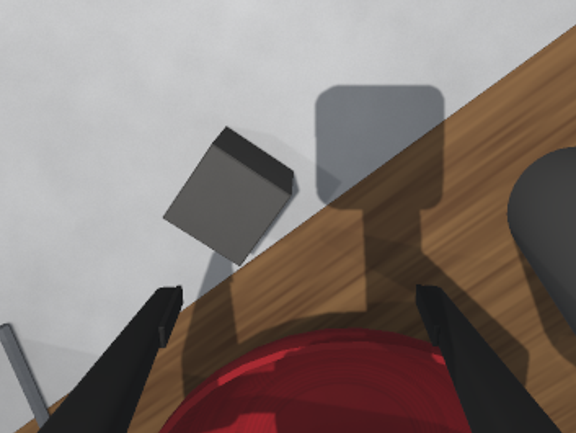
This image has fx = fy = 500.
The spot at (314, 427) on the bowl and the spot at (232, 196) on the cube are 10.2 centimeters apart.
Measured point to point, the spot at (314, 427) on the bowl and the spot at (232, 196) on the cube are 10.2 centimeters apart.
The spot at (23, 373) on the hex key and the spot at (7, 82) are 10.2 centimeters apart.
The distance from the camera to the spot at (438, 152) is 16 centimeters.
